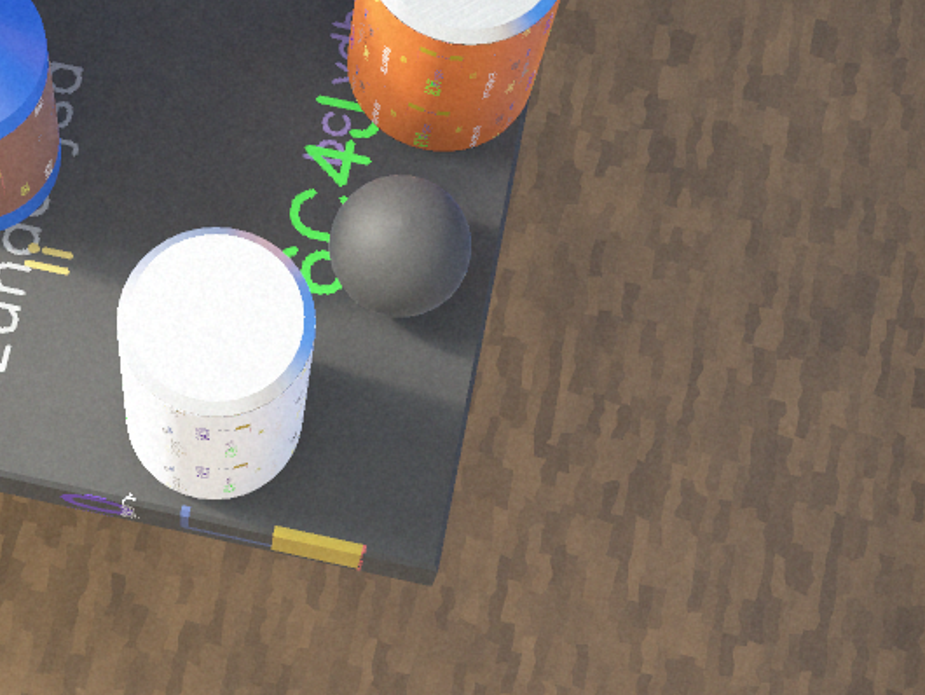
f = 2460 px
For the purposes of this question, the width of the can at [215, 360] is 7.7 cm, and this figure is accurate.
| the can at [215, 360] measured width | 7.7 cm |
